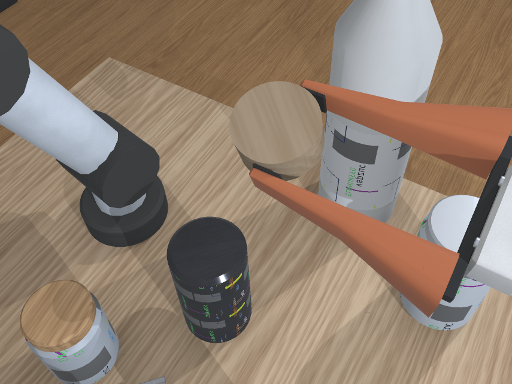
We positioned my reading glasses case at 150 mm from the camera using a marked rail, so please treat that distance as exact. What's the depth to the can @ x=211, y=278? 417 mm
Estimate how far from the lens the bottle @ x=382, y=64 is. 412 mm
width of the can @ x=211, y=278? 62 mm
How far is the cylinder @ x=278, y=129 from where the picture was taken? 287 mm
